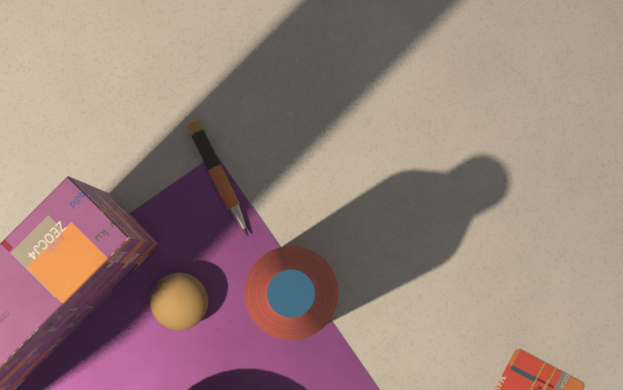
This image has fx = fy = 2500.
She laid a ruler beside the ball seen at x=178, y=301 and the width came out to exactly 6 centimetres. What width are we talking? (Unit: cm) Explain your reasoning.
True size ~ 6.0 cm (your figure)
Answer: 6.0 cm
